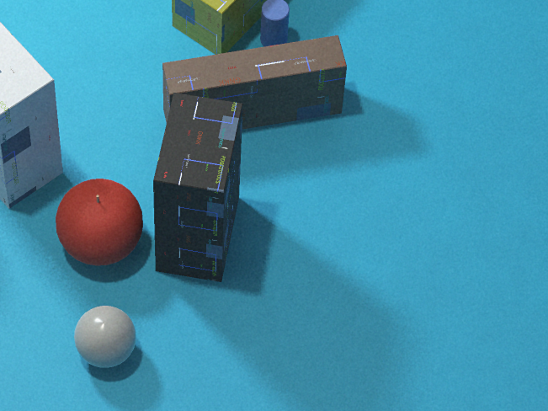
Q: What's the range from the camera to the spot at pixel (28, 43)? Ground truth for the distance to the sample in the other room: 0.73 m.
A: 2.15 m.
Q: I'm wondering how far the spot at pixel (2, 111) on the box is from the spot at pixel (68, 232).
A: 0.14 m.
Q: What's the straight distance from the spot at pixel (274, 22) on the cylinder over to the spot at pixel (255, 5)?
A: 0.04 m.
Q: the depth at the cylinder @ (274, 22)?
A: 2.12 m.
